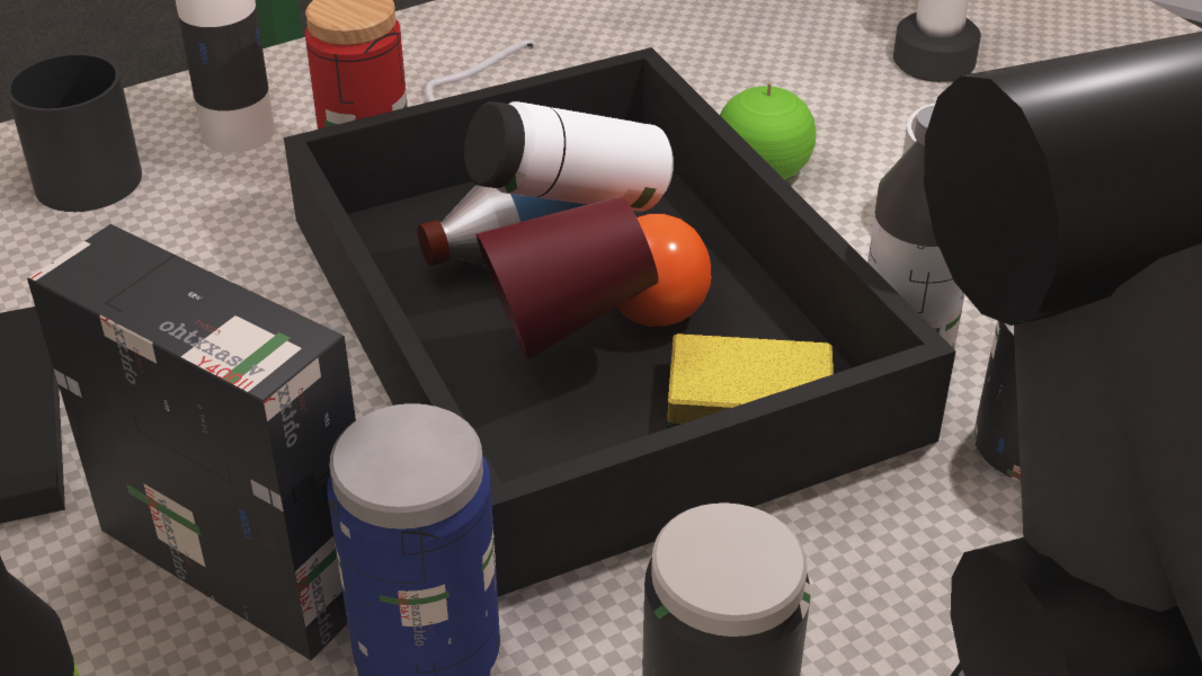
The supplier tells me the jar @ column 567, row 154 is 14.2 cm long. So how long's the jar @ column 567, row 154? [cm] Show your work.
Real size = 14.2 cm (given)
Answer: 14.2 cm
